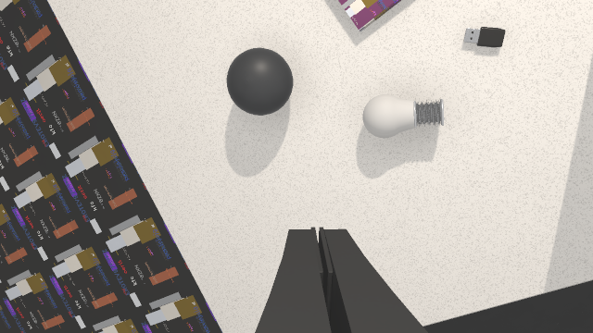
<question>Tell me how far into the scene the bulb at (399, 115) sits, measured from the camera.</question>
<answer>37.3 cm.</answer>
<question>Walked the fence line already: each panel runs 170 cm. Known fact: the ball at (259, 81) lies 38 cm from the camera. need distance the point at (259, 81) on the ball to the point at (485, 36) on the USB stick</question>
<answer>21.1 cm.</answer>
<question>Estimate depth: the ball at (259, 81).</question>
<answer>38 cm.</answer>
